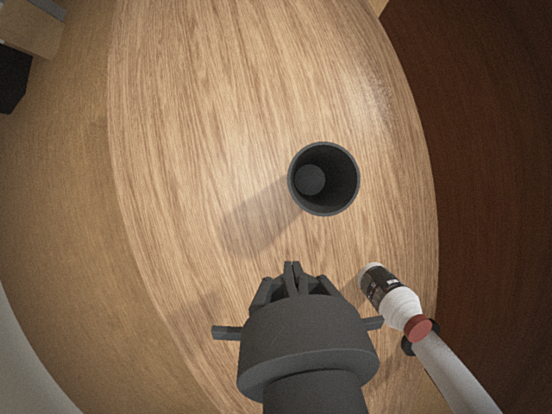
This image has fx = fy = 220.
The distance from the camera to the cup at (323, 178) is 292 millimeters.
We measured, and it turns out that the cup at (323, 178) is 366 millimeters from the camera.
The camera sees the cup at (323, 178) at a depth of 366 millimeters.
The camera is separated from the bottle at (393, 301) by 256 millimeters.
